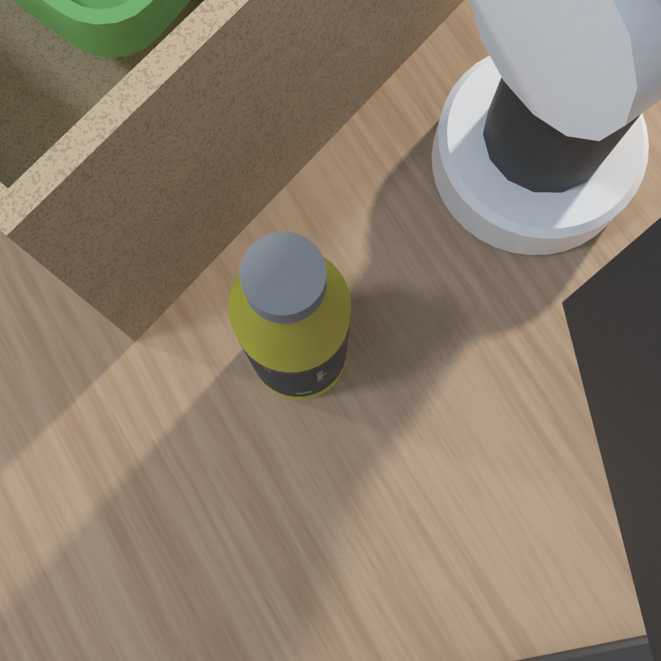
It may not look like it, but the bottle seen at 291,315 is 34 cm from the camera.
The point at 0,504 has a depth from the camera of 50.8 cm.
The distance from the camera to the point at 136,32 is 47.7 cm.
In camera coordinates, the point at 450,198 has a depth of 53 cm.
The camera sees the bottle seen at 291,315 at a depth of 34 cm.
